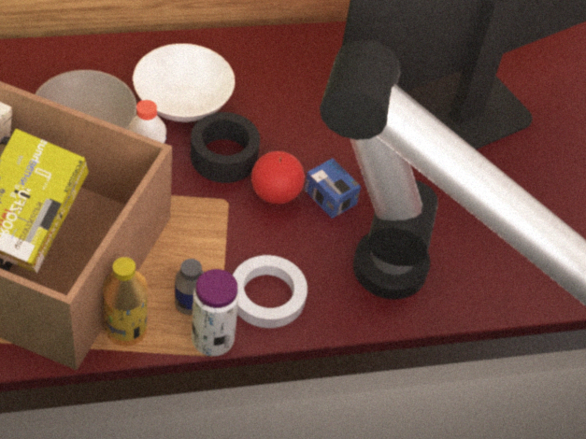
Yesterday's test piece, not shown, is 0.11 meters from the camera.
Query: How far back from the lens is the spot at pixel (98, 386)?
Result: 2.48 meters
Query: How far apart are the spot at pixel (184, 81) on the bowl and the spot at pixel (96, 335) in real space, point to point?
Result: 0.52 meters
